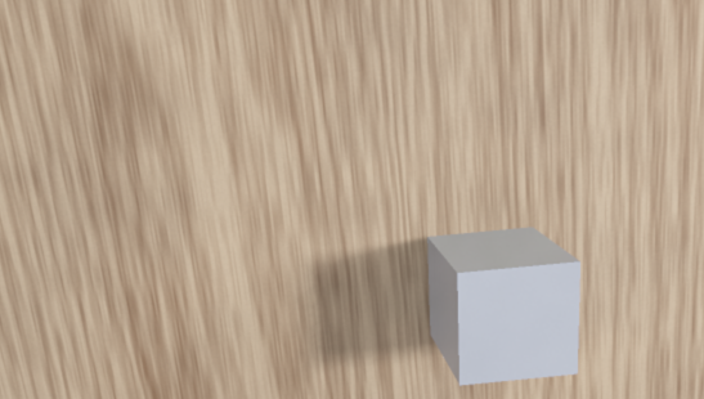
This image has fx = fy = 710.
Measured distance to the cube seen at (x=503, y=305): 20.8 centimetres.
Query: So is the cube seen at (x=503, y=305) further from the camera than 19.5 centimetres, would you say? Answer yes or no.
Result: yes
